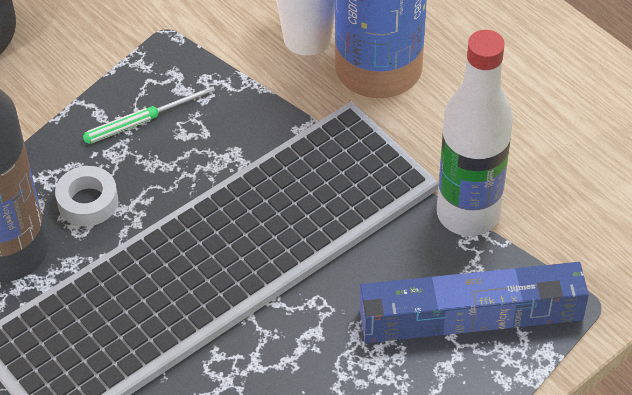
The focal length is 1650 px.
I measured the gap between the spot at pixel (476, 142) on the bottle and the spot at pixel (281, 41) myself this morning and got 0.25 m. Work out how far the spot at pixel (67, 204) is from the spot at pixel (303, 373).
0.21 m
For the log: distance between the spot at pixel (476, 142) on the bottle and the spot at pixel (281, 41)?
0.25 m
